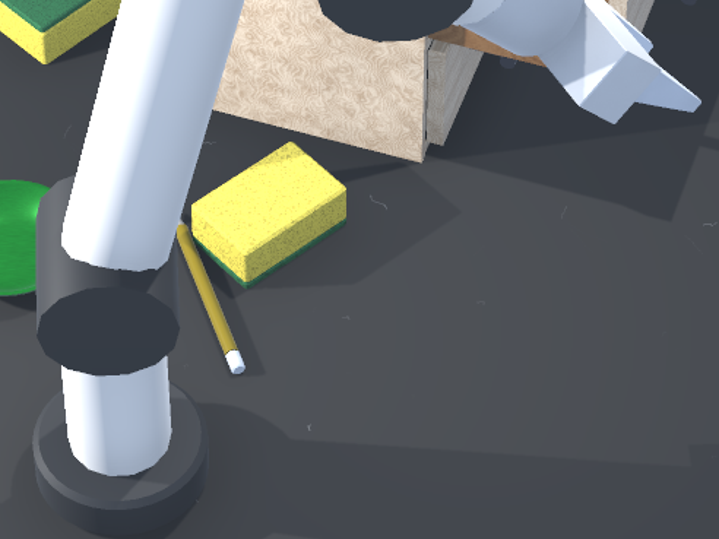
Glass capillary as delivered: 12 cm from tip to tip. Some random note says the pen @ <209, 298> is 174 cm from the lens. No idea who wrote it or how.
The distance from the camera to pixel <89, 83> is 253 cm.
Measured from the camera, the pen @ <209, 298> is 240 cm away.
